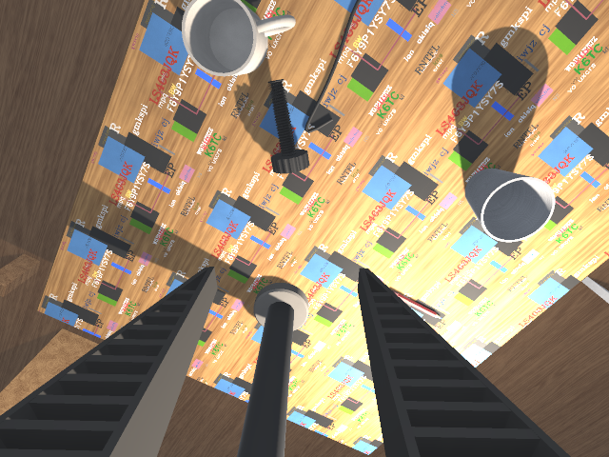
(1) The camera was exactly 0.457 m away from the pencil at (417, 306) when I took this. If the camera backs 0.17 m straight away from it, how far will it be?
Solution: 0.627 m
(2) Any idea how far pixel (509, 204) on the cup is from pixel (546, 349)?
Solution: 1.531 m
